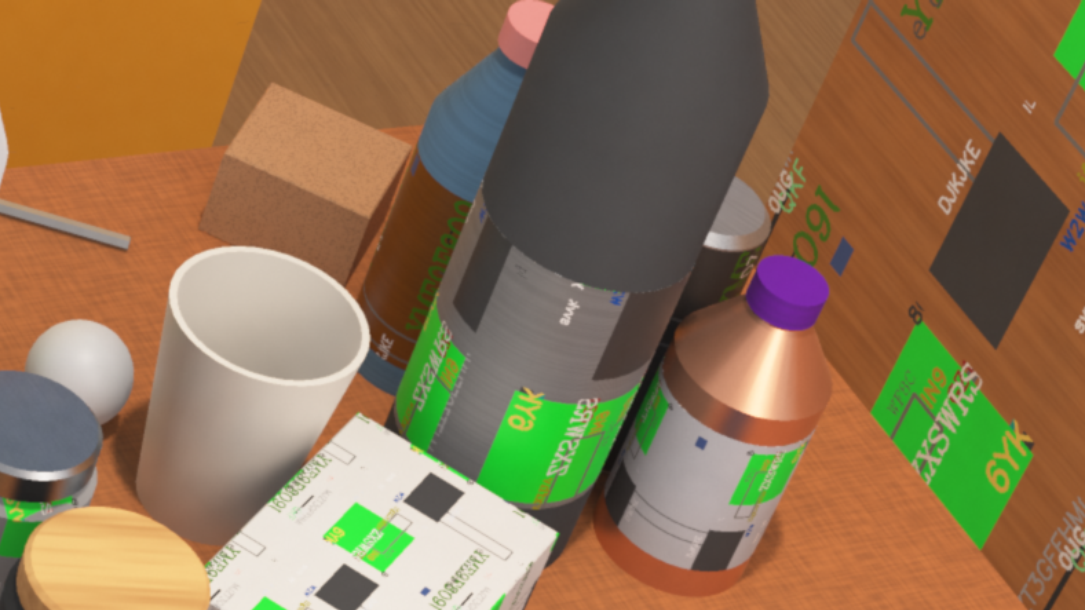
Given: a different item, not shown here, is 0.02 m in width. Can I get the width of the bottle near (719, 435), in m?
It's about 0.07 m across.
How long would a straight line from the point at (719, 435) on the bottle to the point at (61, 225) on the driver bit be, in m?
Somewhere around 0.3 m.
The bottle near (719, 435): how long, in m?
That's around 0.15 m.
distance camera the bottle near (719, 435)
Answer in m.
Its depth is about 1.51 m.
